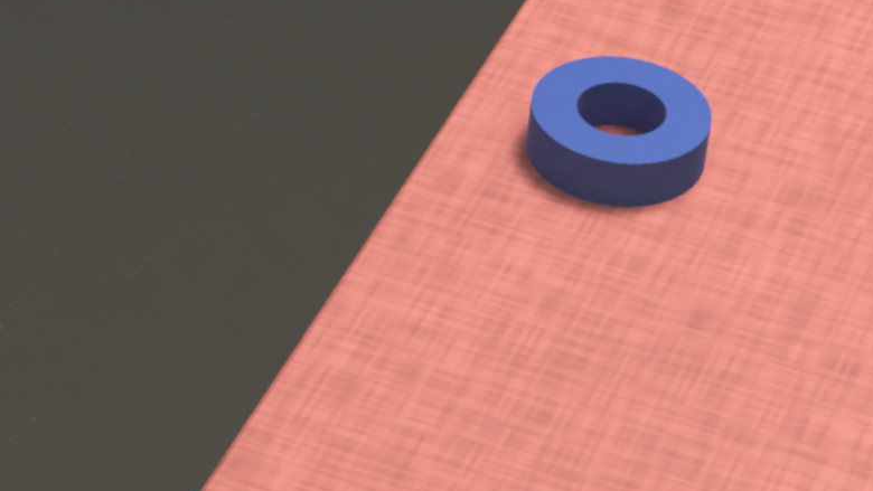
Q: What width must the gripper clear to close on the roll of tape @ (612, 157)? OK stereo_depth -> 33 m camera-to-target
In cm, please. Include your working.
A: 33 m can't be right, so I'll go by the picture.
Distance from the camera: about 134.3 cm
Endpoints: (528, 118), (707, 144)
Size in pixels = sqrt((707 - 528)^2 + (144 - 118)^2) = 181 px
Focal length: about 3840 px
Physical size = distance from the camera * size in pixels / focal length = 134.3 * 181 / 3840 = 6.3 cm
